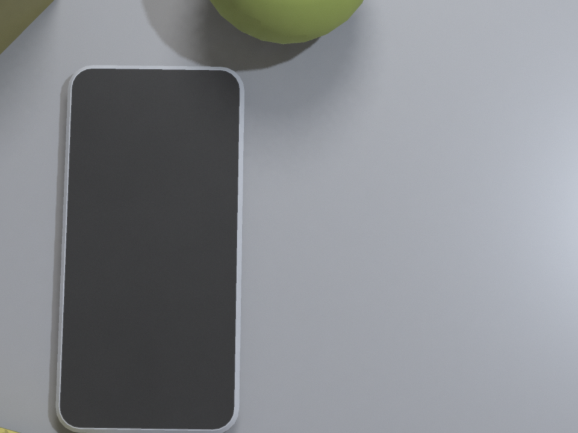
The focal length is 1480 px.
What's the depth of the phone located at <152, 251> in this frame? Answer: 634 millimeters
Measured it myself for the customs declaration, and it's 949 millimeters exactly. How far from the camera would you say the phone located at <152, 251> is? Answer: 949 millimeters
